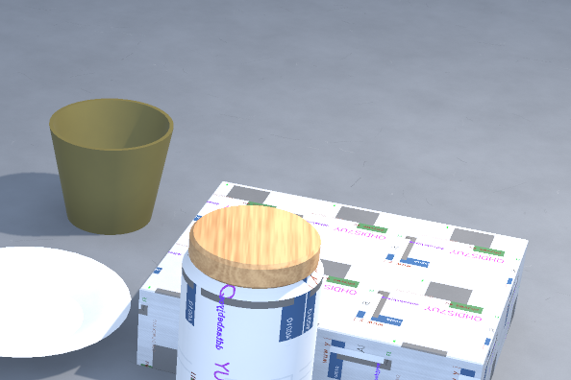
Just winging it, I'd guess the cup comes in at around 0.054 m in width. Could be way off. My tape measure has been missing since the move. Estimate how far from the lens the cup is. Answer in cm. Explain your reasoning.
Real span ≈ 7.7 cm
Edge pixels: (58, 166), (163, 166)
Apparent span = 163 - 58 = 105 px
Focal length ≈ 1540 px
Depth = focal length * real span / apparent span = 1540 * 7.7 / 105 = 112.9 cm
